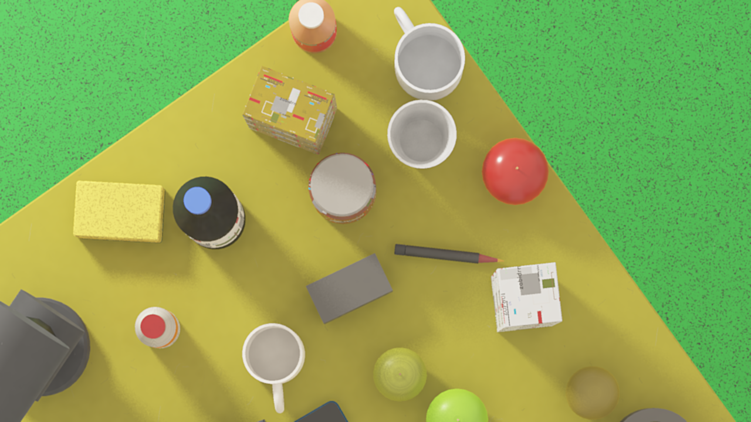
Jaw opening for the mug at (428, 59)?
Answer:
Somewhere near 9 centimeters.
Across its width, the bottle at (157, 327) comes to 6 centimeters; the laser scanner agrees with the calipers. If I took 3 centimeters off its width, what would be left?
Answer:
It works out to 3 centimeters.
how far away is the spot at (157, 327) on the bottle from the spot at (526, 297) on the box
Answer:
49 centimeters
